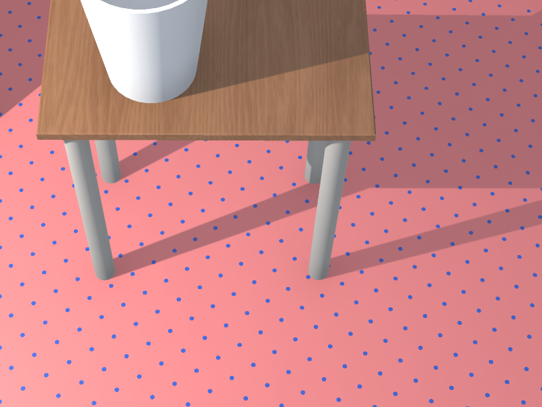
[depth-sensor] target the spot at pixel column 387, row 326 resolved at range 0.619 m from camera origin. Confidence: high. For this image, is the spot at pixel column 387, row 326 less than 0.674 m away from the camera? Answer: Yep
